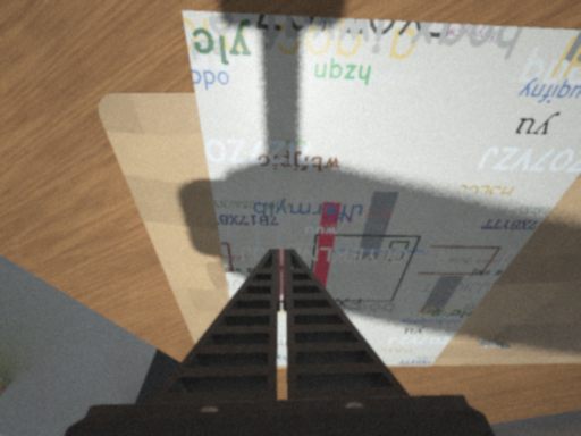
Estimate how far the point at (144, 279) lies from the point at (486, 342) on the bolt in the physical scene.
31.2 cm.

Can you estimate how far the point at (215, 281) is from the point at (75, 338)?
220.3 cm.

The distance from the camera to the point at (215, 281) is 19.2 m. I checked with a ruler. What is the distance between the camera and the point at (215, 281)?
I think there's been a mix-up: it looks like 19.2 cm, not 19.2 m.

